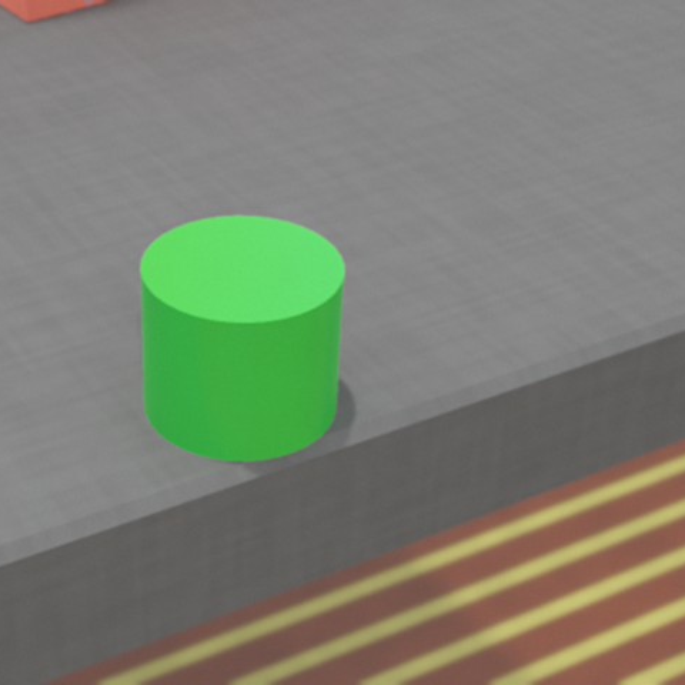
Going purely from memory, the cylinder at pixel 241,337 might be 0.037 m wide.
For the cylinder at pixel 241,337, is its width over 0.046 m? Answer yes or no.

no

